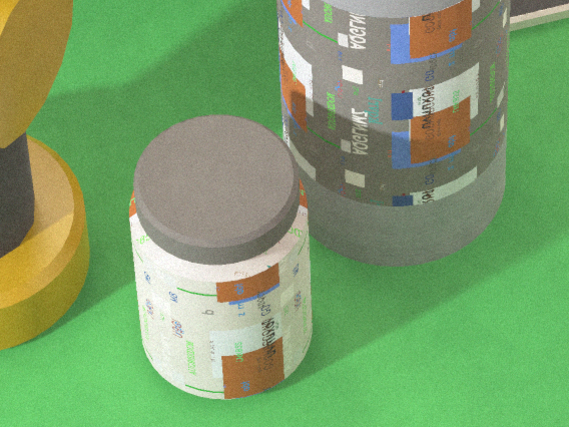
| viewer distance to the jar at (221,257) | 1.43 m |
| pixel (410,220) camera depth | 1.52 m |
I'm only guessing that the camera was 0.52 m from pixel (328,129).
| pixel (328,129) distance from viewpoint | 1.49 m |
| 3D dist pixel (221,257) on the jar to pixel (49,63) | 0.1 m |
